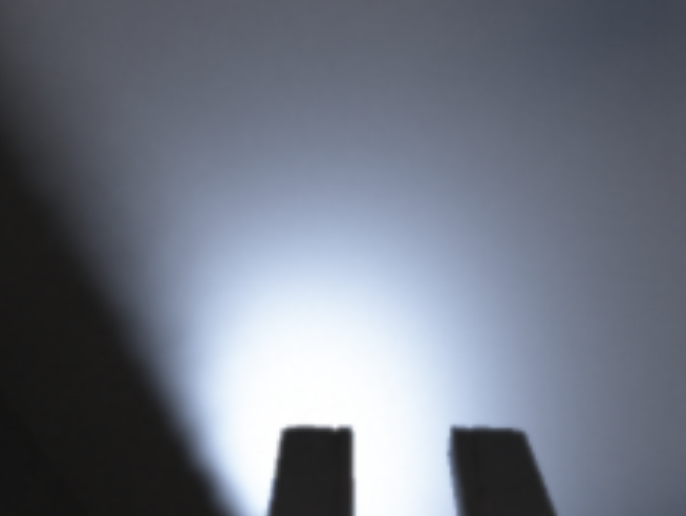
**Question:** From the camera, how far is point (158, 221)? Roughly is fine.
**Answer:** about 21 centimetres

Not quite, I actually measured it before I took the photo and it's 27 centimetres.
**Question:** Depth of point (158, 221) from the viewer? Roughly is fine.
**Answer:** 27 centimetres

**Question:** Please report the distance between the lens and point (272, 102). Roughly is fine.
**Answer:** about 24 centimetres

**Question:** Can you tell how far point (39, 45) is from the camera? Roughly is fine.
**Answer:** about 25 centimetres

